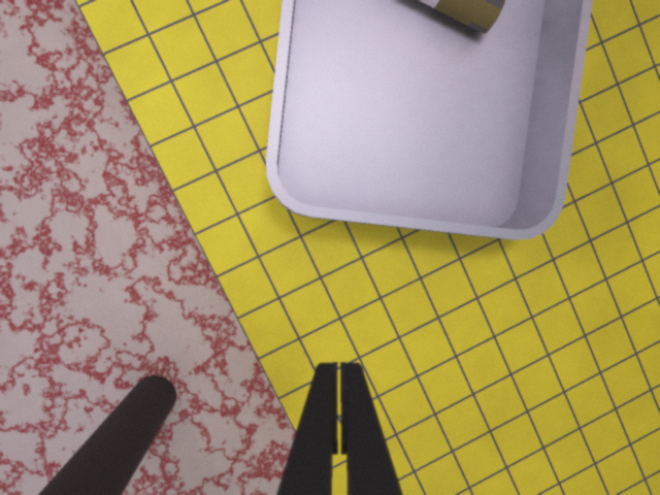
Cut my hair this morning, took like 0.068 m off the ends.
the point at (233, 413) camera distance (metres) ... 0.933
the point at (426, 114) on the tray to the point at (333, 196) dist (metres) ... 0.075
